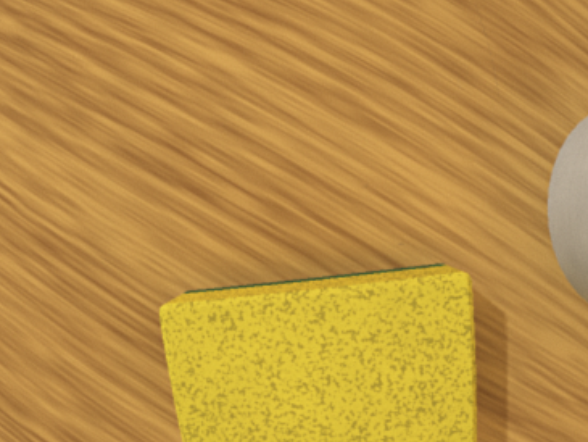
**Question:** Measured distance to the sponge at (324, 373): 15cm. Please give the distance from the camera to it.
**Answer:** 15cm

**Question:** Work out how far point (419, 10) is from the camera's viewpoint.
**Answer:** Around 17.7cm

